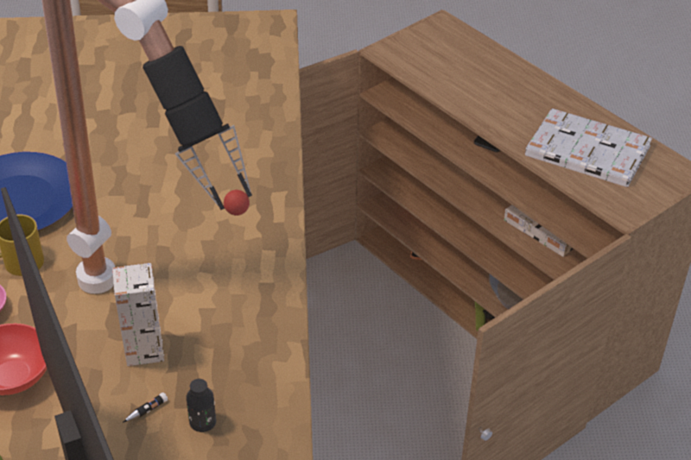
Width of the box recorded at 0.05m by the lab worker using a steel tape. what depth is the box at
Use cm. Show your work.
Real span ≈ 5.0 cm (your figure)
Opposite edges: (118, 317), (157, 311)
Apparent span = √((157 - 118)² + (317 - 311)²) = 39 px
Focal length ≈ 1230 px
Distance from the camera = focal length × real span / apparent span = 1230 × 5.0 / 39 = 157.7 cm
